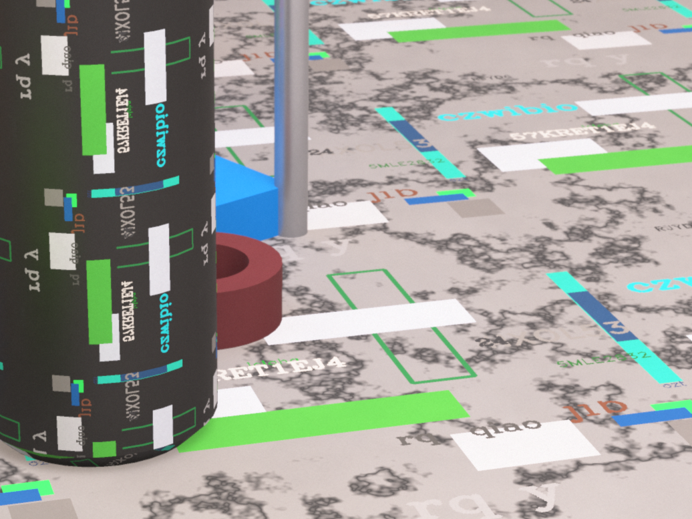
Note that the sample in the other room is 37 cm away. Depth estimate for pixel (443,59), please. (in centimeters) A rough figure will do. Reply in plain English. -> That's 95 cm.
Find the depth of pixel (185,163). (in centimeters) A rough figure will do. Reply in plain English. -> Its depth is about 55 cm.
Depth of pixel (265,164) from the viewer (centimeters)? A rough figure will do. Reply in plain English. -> 81 cm, roughly.
